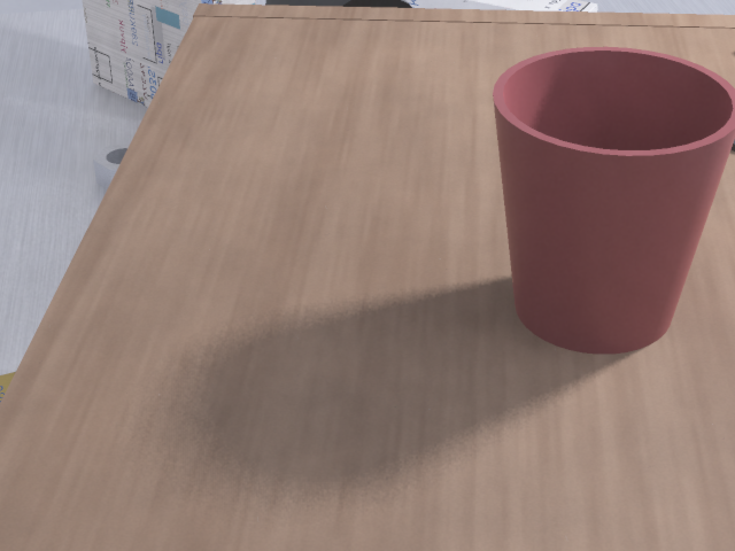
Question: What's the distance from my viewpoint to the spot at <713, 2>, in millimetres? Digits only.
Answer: 1264

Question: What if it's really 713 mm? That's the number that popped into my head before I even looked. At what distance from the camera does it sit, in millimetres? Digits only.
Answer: 1264

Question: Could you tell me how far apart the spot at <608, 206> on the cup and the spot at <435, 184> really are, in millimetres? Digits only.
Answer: 136

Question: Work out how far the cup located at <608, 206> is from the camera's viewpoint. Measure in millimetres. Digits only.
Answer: 365

